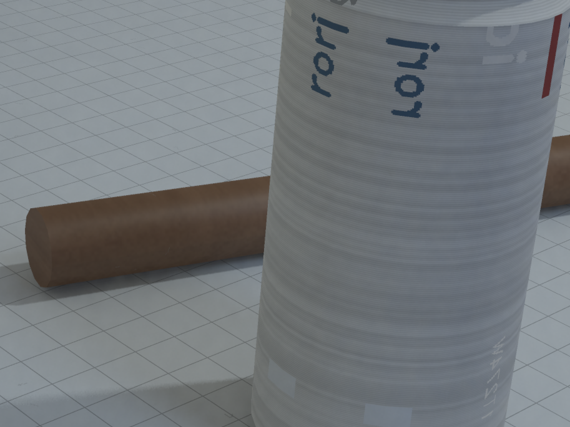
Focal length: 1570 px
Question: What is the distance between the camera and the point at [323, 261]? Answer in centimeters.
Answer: ~37.3cm

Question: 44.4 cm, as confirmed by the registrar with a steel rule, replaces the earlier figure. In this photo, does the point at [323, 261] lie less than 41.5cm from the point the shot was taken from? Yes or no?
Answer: no

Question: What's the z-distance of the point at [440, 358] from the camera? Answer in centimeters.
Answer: ~45cm

